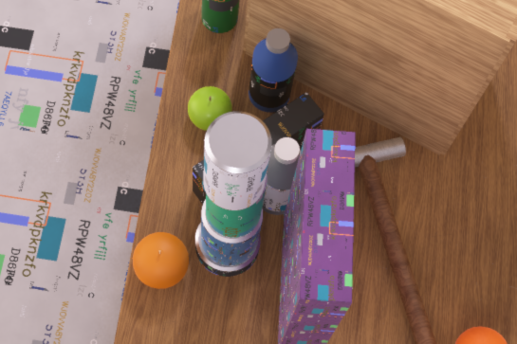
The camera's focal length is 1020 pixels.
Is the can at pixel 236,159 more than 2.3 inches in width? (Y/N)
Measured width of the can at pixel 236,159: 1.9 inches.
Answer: N.
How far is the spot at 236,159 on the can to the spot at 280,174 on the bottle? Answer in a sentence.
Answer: Between the spot at 236,159 on the can and the spot at 280,174 on the bottle, the distance is 8.2 inches.
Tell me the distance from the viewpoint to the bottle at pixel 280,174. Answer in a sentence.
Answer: The distance from the camera to the bottle at pixel 280,174 is 37.2 inches.
